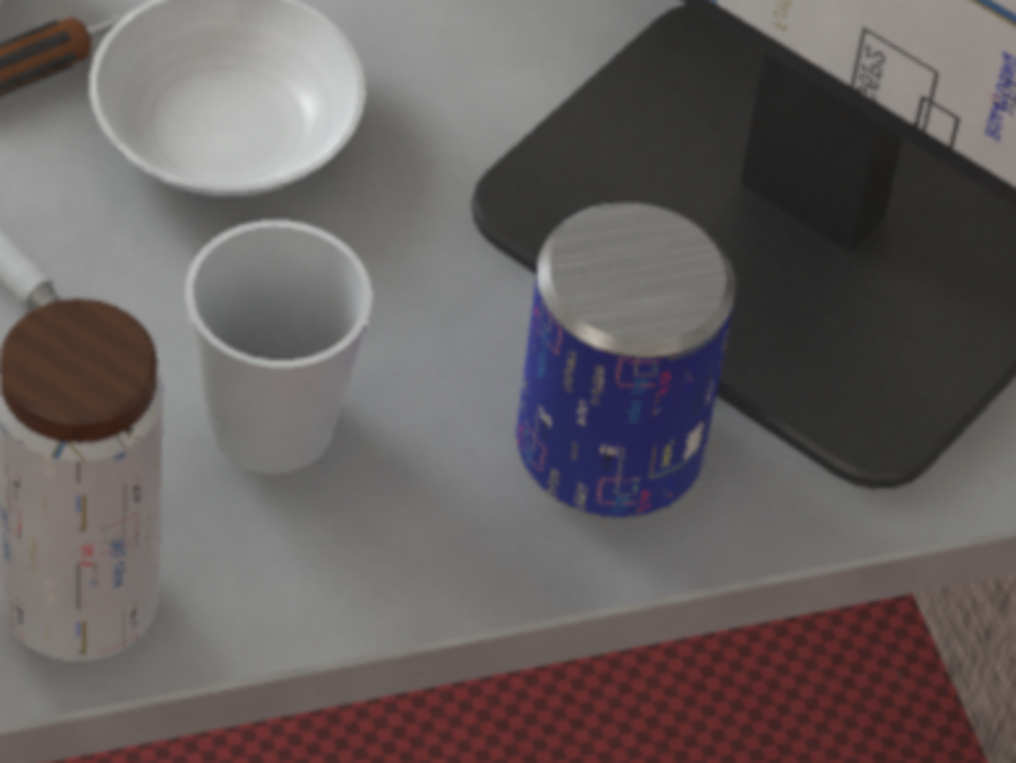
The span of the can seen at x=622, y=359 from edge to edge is 0.07 m.
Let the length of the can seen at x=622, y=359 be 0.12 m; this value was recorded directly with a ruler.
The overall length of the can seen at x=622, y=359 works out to 0.12 m.
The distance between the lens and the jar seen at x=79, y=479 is 1.37 m.
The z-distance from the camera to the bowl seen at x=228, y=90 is 1.65 m.
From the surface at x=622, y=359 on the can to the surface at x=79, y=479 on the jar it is 0.21 m.
